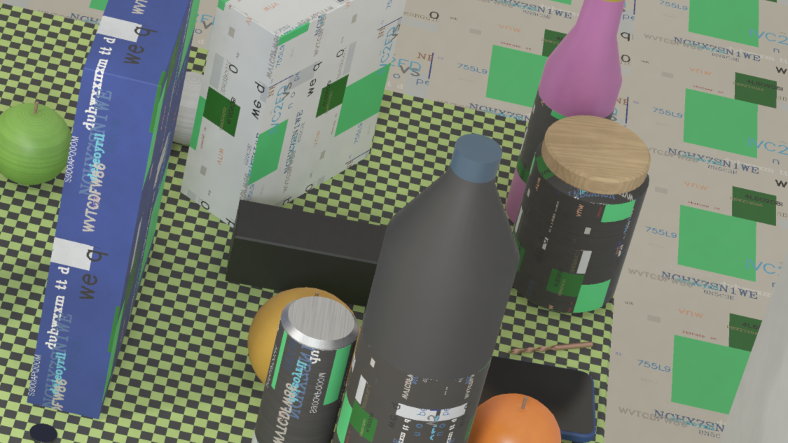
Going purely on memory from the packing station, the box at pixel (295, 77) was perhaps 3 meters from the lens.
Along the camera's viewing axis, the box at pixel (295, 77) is 2.24 meters out.
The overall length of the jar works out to 0.15 meters.
